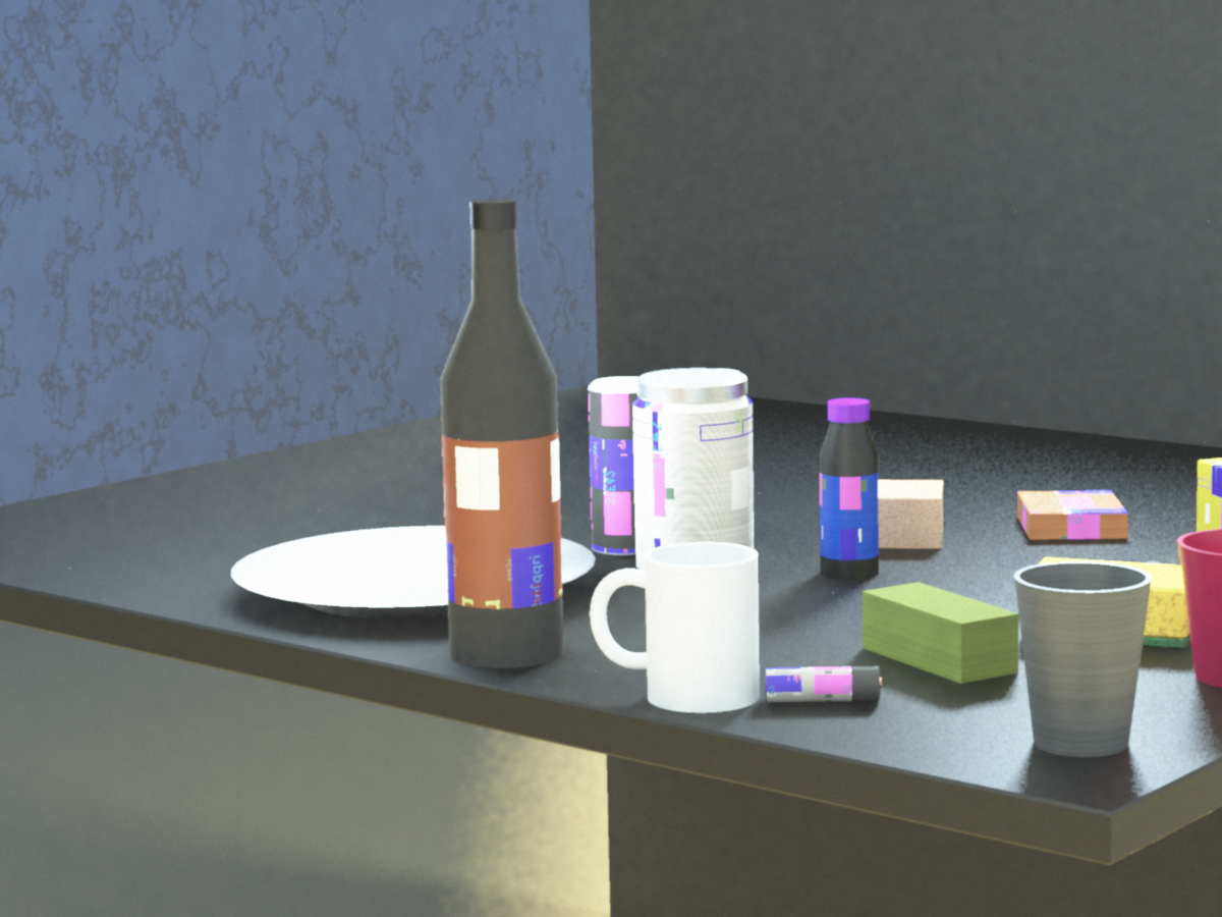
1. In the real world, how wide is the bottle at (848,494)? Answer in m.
0.04 m
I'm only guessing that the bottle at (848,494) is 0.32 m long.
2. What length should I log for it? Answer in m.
0.13 m
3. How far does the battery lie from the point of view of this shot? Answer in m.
1.69 m
